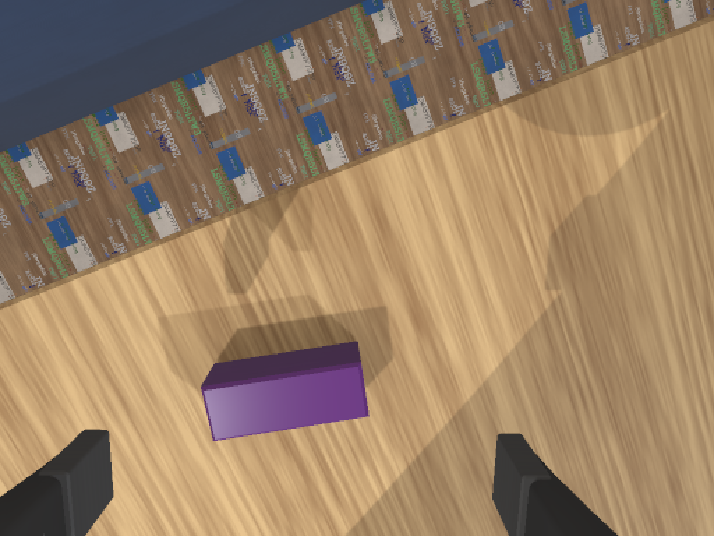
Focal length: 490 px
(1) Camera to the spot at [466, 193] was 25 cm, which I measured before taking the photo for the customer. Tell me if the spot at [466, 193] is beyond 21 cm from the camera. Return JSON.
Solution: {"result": true}
